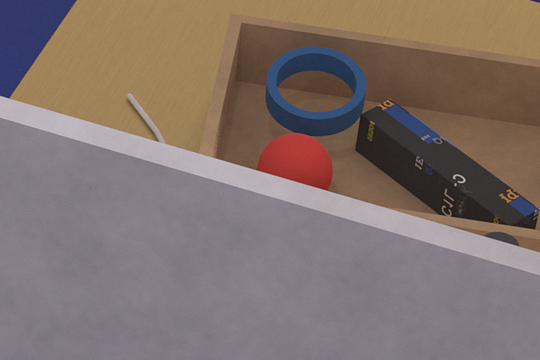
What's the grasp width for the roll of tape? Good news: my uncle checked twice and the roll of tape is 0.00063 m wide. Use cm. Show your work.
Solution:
0.00063 m can't be right, so I'll go by the picture.
Depth ≈ 222.0 cm
Edges: (265, 88), (364, 94)
Apparent span = √((364 − 265)² + (94 − 88)²) = 99 px
Focal length ≈ 2370 px
Real span = depth × apparent span ÷ focal length = 222.0 × 99 ÷ 2370 = 9.3 cm
